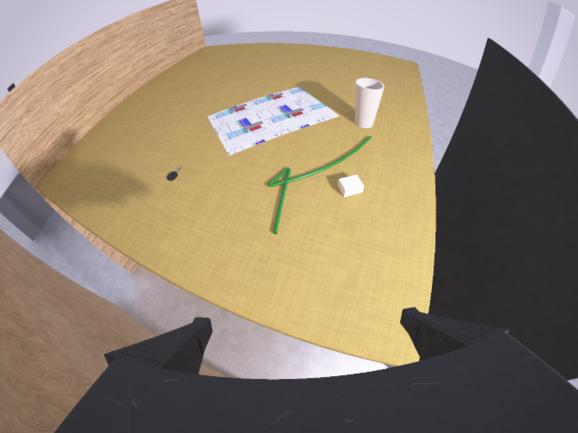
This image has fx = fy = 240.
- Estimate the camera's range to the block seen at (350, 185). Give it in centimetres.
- The depth is 41.7 centimetres.
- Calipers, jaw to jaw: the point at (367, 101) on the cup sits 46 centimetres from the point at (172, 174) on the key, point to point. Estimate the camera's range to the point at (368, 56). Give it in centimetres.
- 87.9 centimetres.
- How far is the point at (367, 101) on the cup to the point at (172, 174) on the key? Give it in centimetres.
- It's 46 centimetres, as stated.
